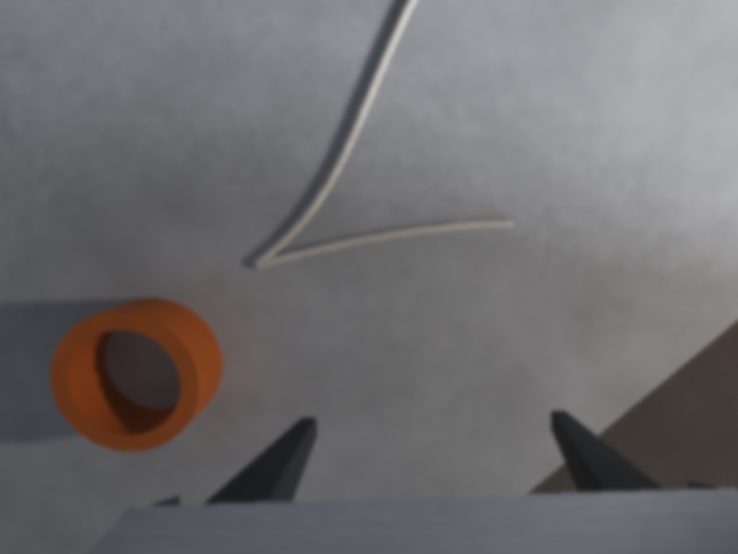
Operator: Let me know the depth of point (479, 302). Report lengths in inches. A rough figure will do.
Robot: About 18 inches.
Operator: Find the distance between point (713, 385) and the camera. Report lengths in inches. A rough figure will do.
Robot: About 32 inches.
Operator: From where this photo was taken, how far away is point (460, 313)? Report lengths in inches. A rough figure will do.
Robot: About 18 inches.
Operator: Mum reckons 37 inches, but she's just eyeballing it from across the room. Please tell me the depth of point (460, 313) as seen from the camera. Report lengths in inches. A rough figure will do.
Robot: About 18 inches.
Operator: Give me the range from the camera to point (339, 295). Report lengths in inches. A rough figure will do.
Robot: About 18 inches.
